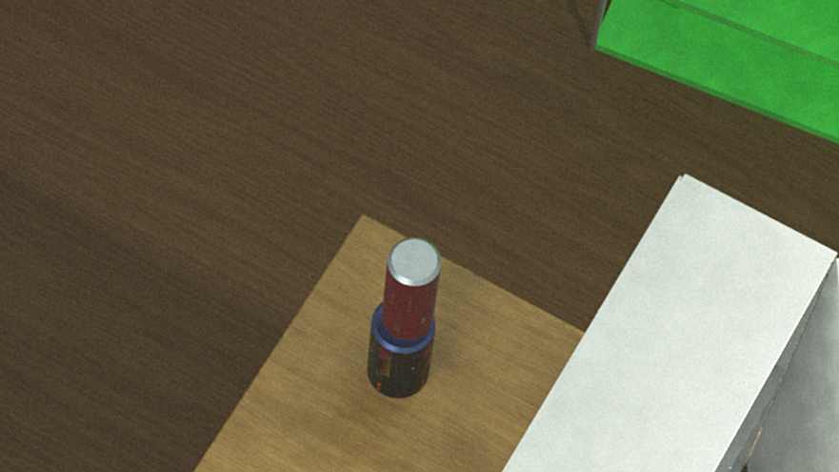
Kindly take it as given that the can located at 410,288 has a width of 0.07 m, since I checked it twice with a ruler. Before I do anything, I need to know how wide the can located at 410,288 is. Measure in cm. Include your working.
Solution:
Physical size ≈ 7.0 cm (from the question)
Answer: 7.0 cm
